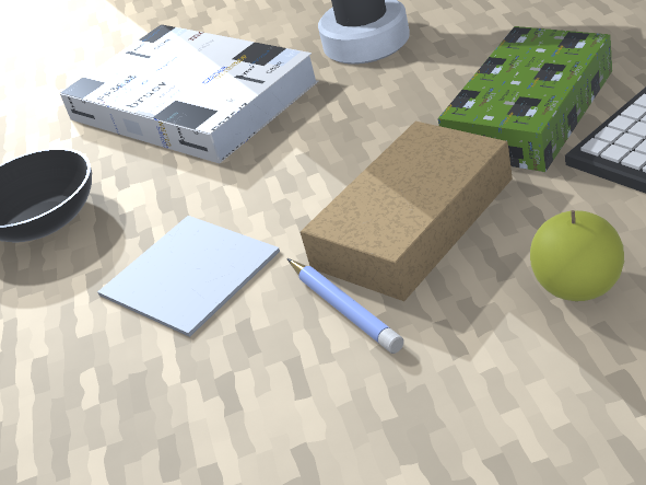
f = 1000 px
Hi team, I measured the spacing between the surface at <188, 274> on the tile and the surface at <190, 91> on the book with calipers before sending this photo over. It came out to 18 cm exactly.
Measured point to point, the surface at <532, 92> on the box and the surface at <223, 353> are 25 cm apart.
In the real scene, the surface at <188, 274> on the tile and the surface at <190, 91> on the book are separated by 18 cm, point to point.
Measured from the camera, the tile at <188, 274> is 58 cm away.
